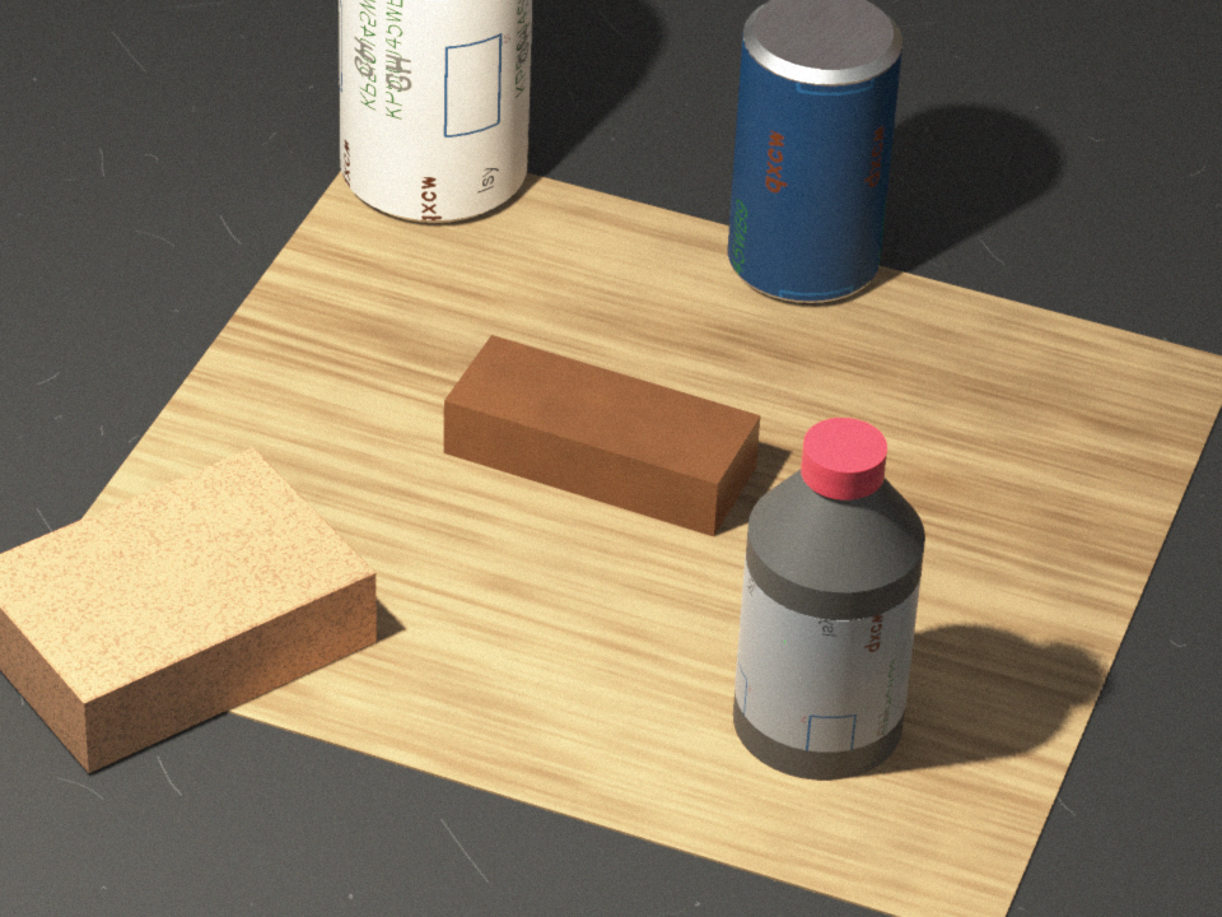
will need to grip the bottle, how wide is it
roughly 6 cm

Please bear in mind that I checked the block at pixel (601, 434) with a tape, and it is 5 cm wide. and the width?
5 cm wide.

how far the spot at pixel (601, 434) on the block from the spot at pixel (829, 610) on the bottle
Straight line: 18 cm.

